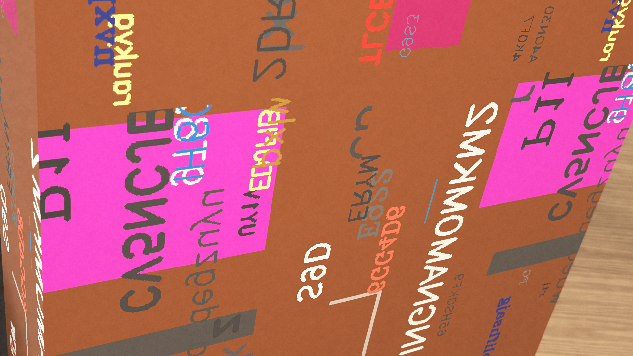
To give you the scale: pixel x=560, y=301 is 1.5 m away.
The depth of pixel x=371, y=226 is 0.225 m.
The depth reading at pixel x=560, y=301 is 1.5 m.
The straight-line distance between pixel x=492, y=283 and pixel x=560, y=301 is 1.307 m.
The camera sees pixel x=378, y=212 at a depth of 0.223 m.
